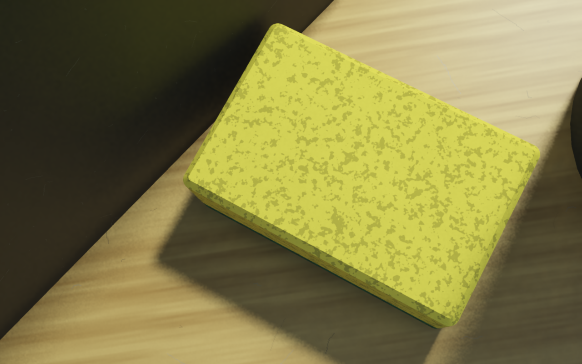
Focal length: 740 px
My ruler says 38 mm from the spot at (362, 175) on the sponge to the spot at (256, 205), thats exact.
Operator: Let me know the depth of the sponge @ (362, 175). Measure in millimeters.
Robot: 256 mm.
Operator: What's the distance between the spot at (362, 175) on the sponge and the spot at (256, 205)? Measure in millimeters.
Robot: 38 mm.
